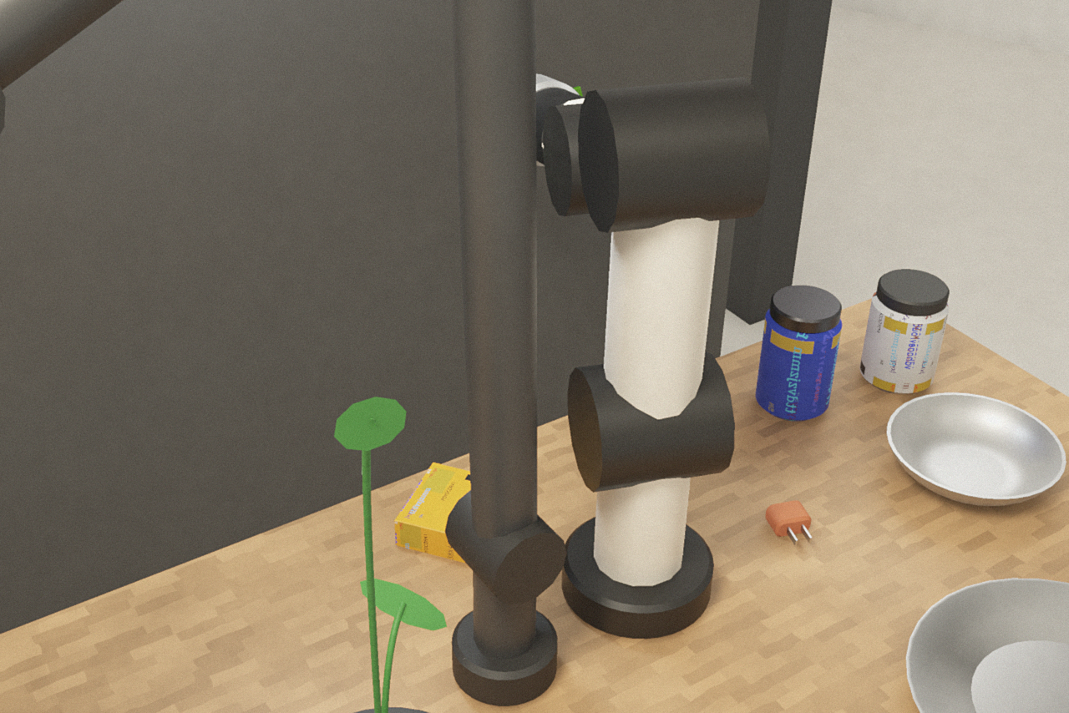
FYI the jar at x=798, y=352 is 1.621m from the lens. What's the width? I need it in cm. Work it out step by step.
Distance ≈ 162.1 cm (given)
Opposite edges: (762, 346), (836, 359)
Size in the image = √((836 - 762)² + (359 - 346)²) = 75 px
Focal length ≈ 1360 px
Physical size = distance · size in the image / focal length = 162.1 · 75 / 1360 = 8.9 cm
